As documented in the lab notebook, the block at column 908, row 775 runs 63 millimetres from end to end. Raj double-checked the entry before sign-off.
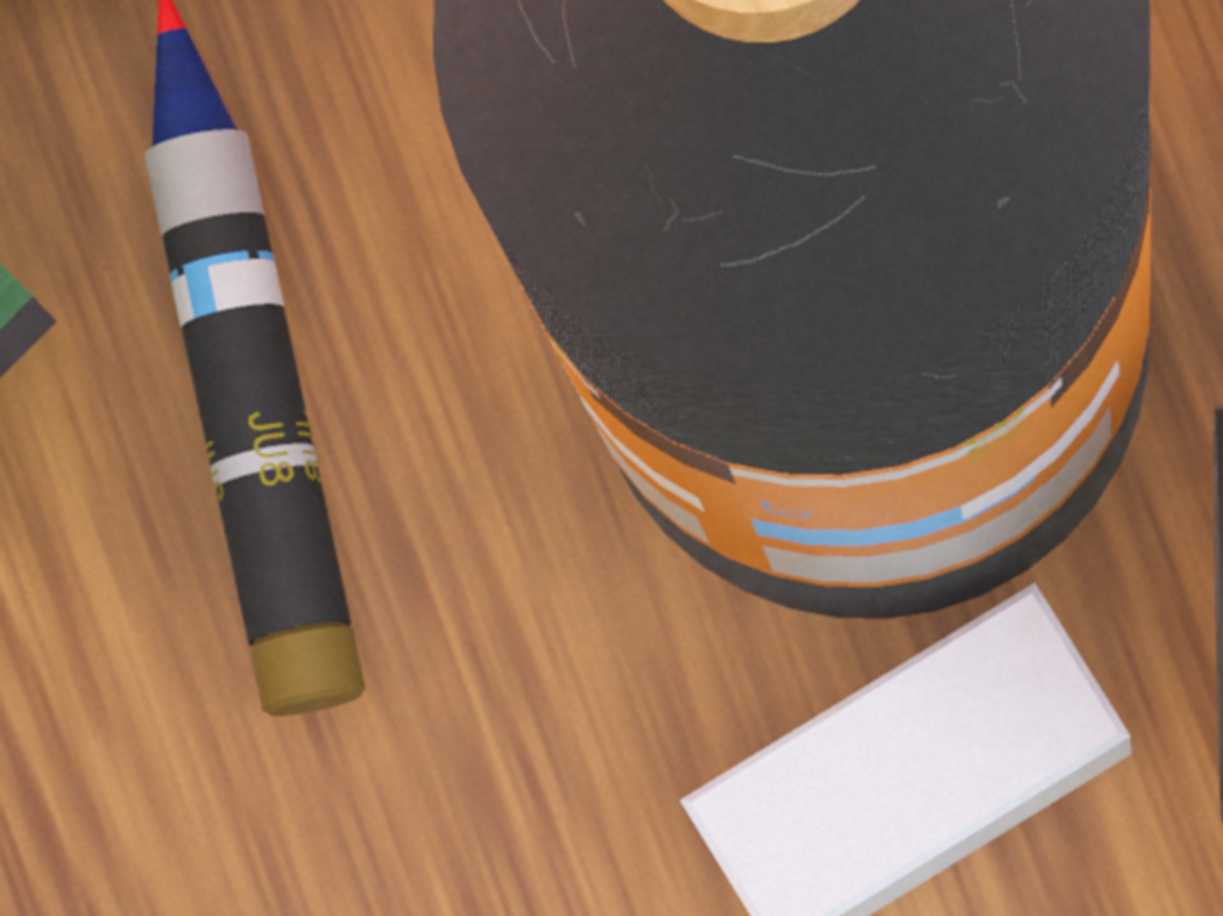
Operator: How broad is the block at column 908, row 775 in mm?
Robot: 29 millimetres wide.
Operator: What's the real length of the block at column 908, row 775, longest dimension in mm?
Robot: 63 millimetres end to end.
